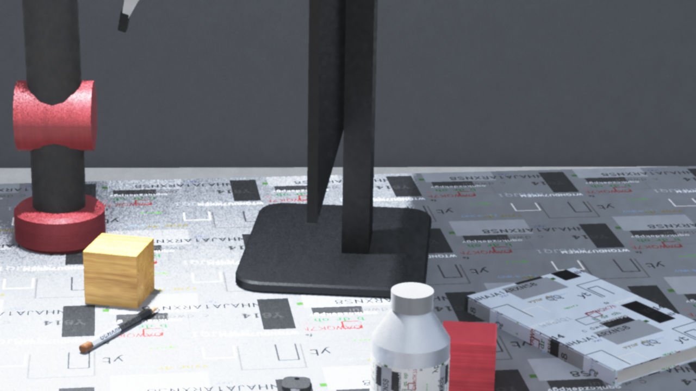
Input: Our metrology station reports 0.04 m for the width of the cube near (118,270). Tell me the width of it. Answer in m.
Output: 0.04 m
